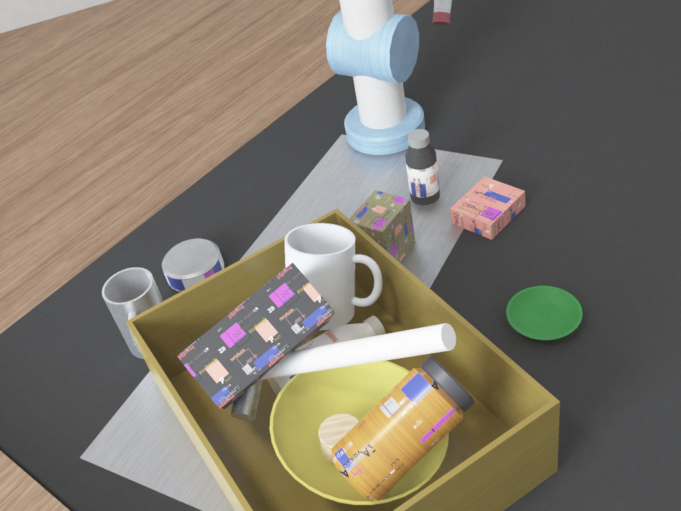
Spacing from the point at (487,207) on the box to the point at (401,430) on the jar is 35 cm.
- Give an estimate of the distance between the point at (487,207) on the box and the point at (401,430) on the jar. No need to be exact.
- 35 cm.
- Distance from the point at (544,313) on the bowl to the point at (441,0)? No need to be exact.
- Roughly 47 cm.
